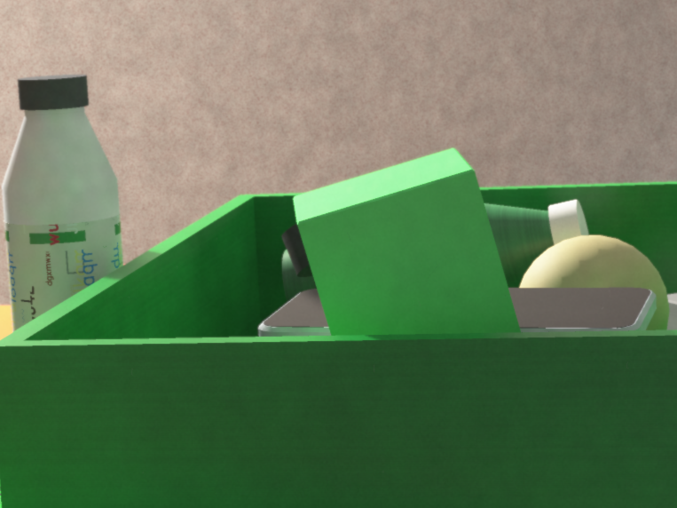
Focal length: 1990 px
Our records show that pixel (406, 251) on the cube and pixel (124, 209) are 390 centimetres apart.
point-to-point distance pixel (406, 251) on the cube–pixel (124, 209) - 390 centimetres.
